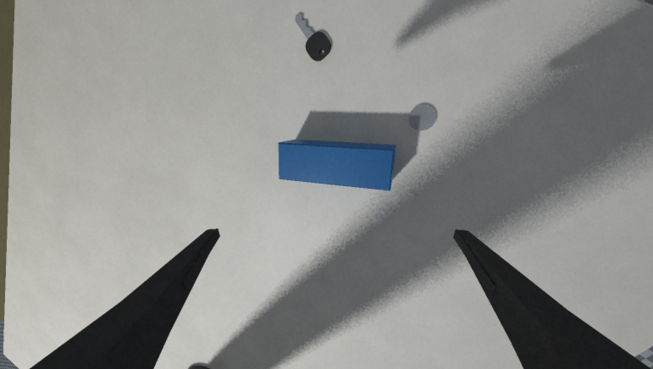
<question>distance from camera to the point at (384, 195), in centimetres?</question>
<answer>22.4</answer>
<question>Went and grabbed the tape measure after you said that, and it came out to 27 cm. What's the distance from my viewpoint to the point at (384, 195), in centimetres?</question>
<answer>27</answer>
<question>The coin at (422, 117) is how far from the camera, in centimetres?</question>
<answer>24.1</answer>
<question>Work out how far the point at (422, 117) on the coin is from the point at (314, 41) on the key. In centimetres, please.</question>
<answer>12.7</answer>
